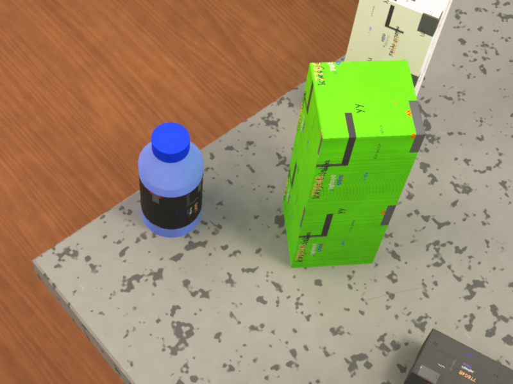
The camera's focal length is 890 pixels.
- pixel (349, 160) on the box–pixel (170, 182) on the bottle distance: 15.5 cm
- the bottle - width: 5.1 cm
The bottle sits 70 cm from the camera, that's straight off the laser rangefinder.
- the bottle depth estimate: 70 cm
